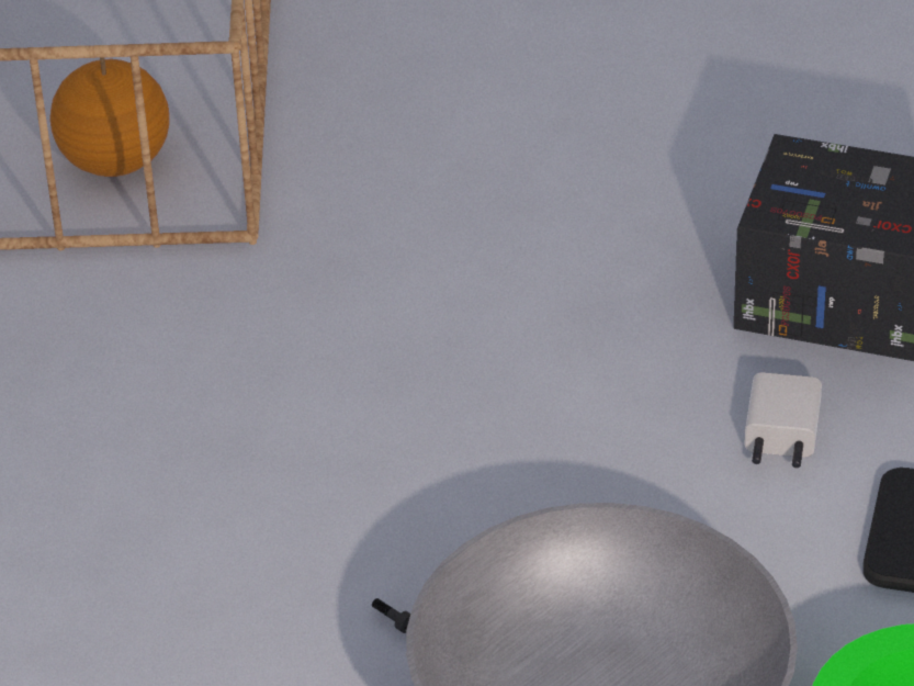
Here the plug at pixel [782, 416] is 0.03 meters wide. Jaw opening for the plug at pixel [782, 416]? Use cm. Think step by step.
True span = 3.0 cm (your figure)
So the width is 3.0 cm.
